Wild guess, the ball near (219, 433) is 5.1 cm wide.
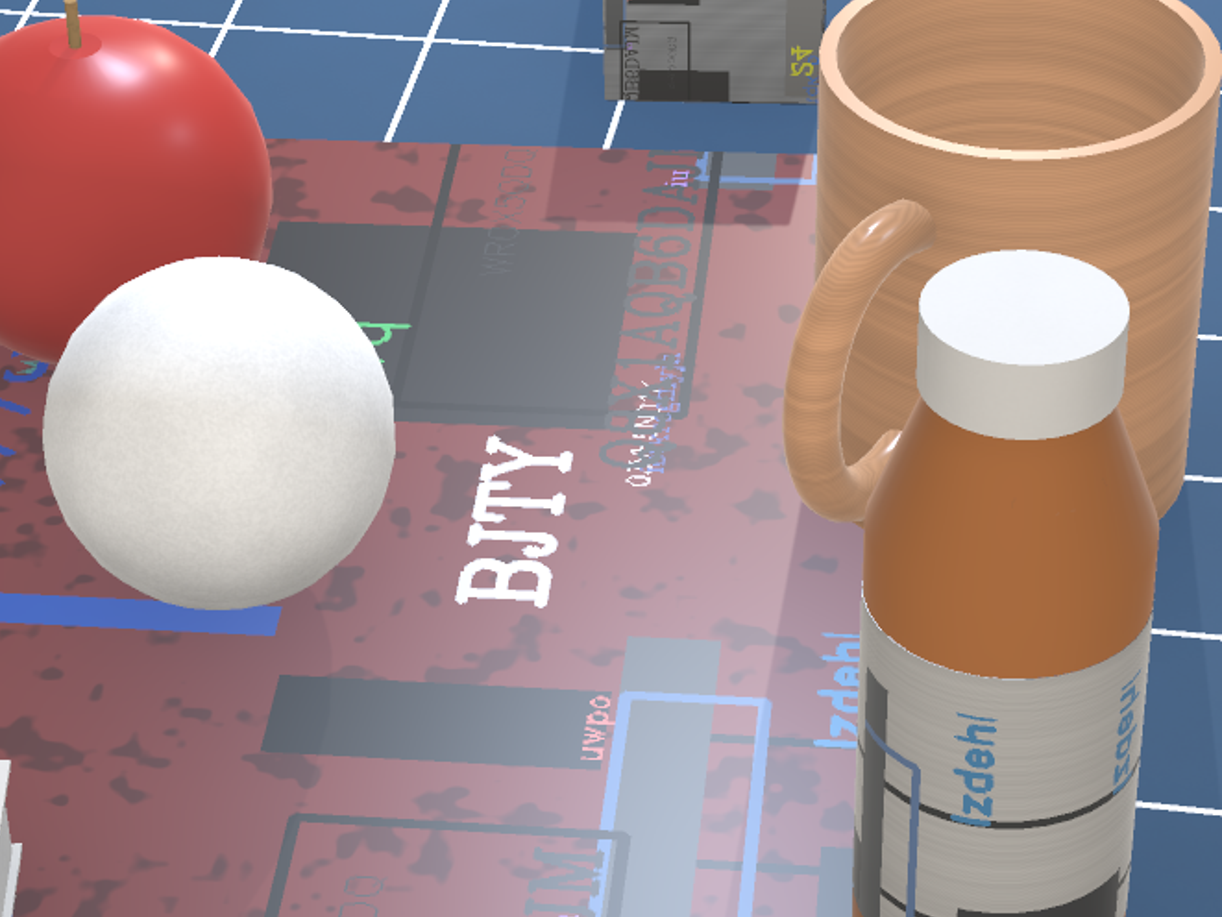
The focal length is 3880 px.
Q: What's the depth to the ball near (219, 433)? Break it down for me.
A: Real span ≈ 6.3 cm
Edge pixels: (43, 433), (394, 433)
Span in the image = 394 - 43 = 351 px
Distance from the camera = focal length * real span / span in the image = 3880 * 6.3 / 351 = 69.6 cm
